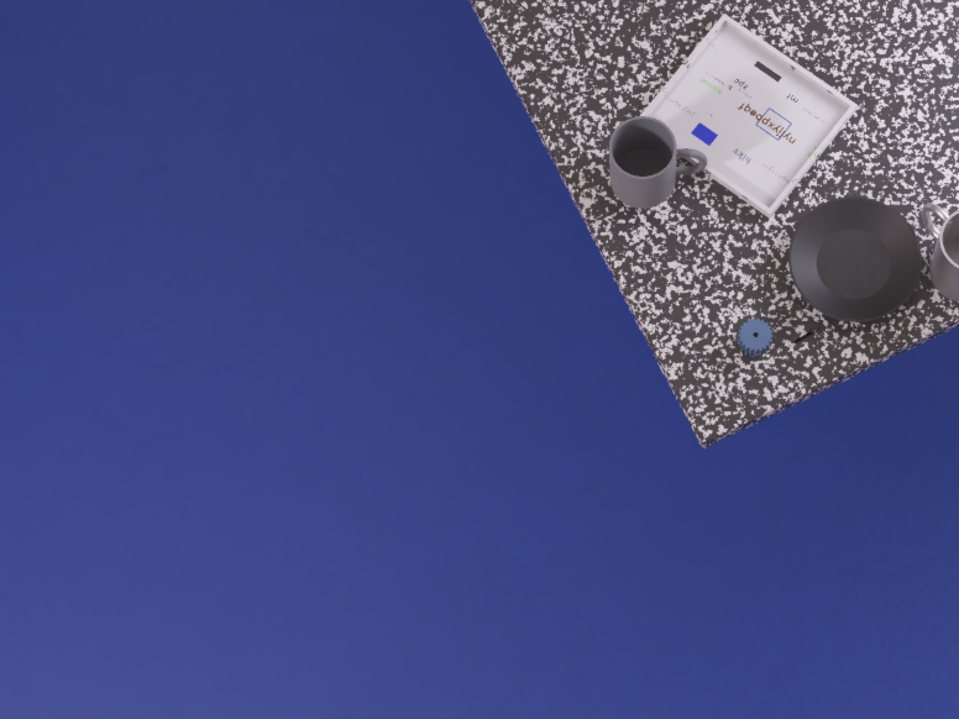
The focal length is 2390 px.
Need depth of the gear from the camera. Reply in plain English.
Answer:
275 cm or so.
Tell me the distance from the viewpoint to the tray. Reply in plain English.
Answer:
Looks like 285 cm.
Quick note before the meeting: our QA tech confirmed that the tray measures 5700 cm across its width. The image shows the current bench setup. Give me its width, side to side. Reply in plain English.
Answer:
5700 cm can't be right. It looks like about 20 cm.
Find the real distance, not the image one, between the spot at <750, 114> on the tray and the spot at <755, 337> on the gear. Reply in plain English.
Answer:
I'd say 29 cm.
